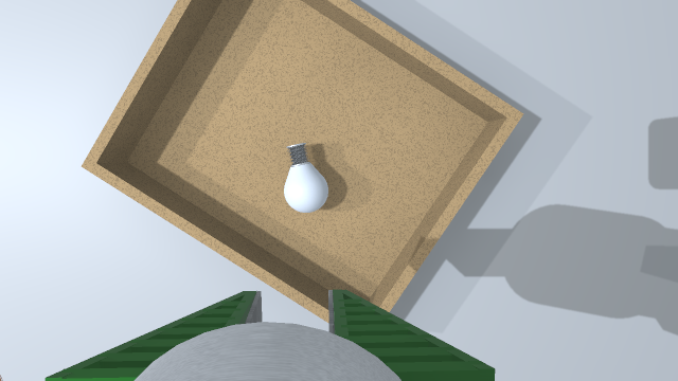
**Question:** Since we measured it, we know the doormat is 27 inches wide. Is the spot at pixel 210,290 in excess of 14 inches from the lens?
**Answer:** no

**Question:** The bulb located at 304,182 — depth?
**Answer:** approx. 9.2 inches

